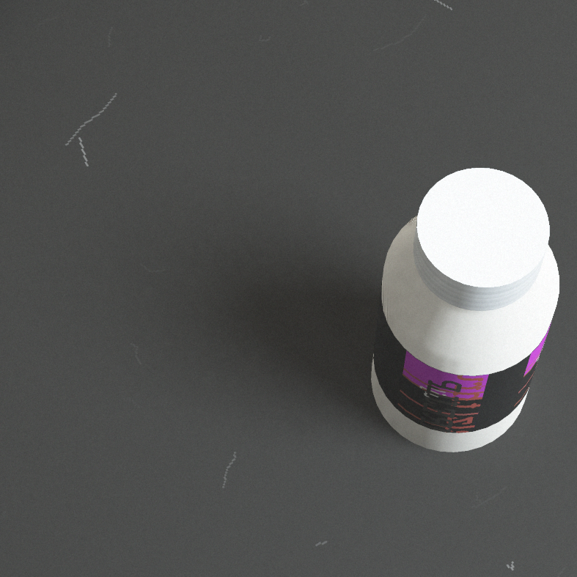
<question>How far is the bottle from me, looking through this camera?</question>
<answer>Roughly 0.428 meters from the viewpoint.</answer>
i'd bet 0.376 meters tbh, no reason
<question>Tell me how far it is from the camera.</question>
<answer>The camera is 0.428 meters from the bottle.</answer>
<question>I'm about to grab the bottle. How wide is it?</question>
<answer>roughly 0.041 meters</answer>
